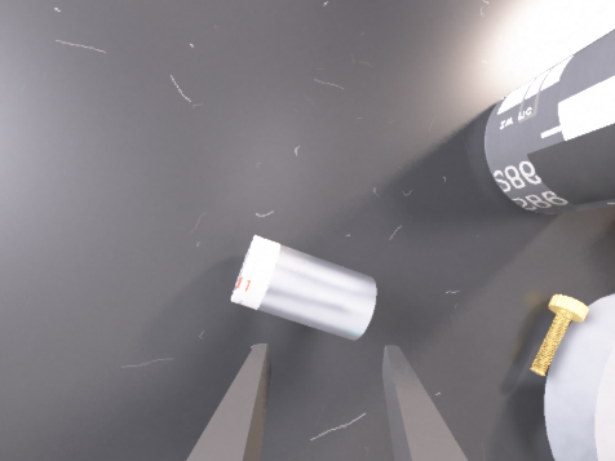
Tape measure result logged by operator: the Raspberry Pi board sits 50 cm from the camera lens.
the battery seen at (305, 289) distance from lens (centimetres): 12.2
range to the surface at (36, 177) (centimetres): 13.1
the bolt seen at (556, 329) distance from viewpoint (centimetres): 16.1
